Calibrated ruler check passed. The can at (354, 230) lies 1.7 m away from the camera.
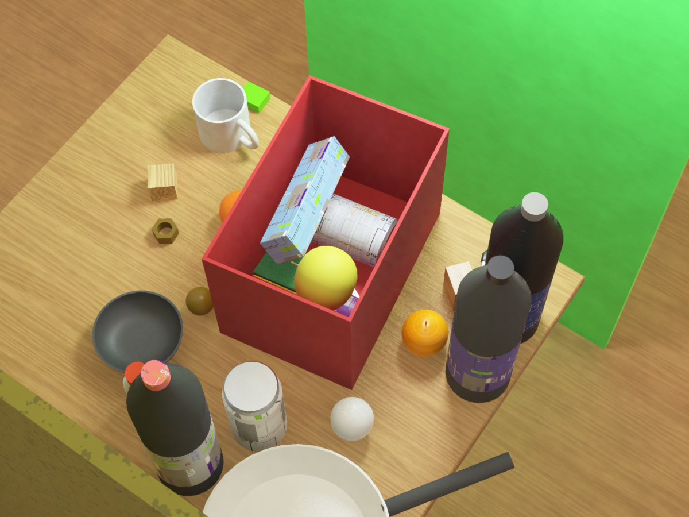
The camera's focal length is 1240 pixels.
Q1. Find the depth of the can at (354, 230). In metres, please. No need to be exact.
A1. 1.7 m

